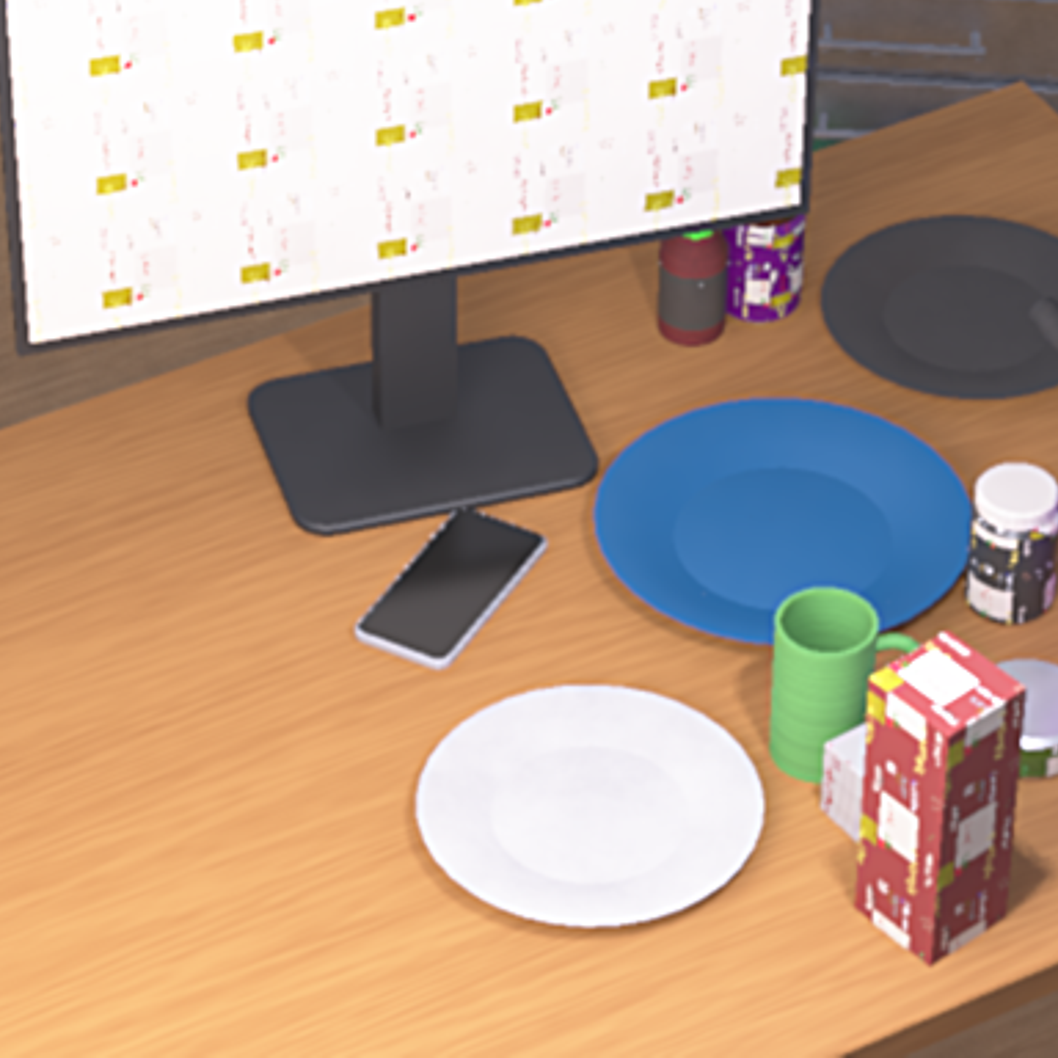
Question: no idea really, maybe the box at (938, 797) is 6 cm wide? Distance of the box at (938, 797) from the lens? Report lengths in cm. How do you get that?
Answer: Physical size ≈ 9.4 cm
Endpoints: (864, 792), (1015, 805)
Size in the image = √((1015 − 864)² + (805 − 792)²) = 152 px
Focal length ≈ 5240 px
Distance from the camera = focal length × physical size / size in the image = 5240 × 9.4 / 152 = 324.1 cm
